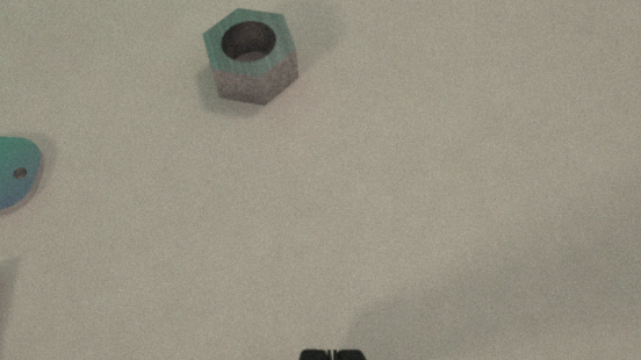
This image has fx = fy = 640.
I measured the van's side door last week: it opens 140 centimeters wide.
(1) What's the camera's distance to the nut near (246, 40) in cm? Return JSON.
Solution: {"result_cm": 20}
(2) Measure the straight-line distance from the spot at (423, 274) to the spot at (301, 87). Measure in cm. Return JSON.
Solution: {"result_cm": 7}
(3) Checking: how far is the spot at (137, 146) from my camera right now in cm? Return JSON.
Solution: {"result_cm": 19}
